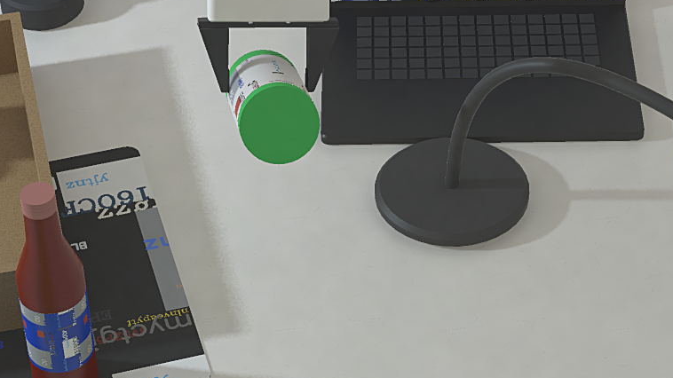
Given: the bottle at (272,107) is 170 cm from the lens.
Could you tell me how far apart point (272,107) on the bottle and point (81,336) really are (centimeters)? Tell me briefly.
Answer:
26 cm
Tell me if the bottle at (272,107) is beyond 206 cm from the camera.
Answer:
No
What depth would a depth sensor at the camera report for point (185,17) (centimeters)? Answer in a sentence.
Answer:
It's 223 cm away.
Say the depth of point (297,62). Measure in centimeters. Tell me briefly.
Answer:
Depth: 217 cm.
